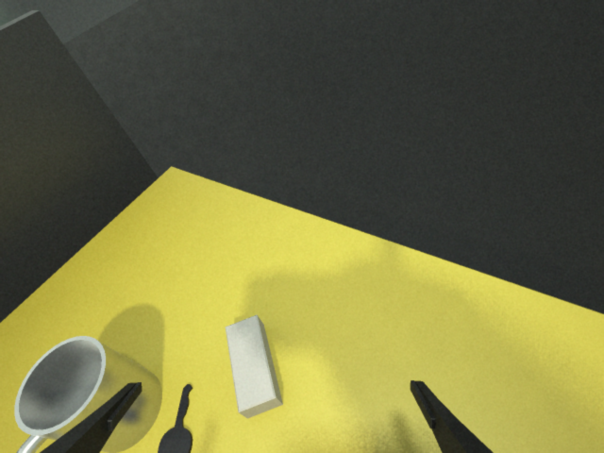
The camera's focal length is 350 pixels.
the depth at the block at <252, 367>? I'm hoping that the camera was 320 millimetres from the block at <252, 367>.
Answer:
279 millimetres from the camera.
